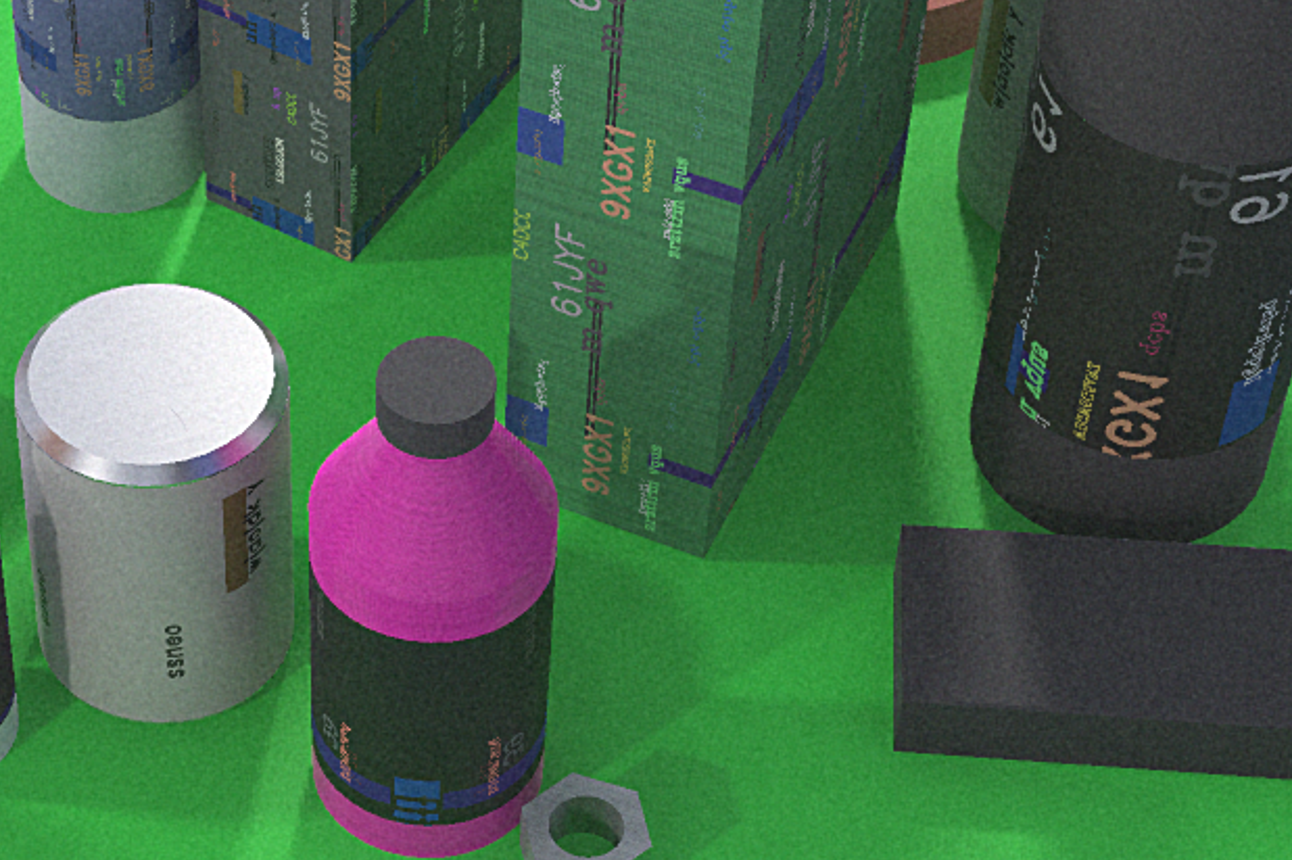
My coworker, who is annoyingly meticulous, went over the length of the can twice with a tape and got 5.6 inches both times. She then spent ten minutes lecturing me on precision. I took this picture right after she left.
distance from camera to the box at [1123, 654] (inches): 47.3
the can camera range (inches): 44.9
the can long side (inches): 5.6
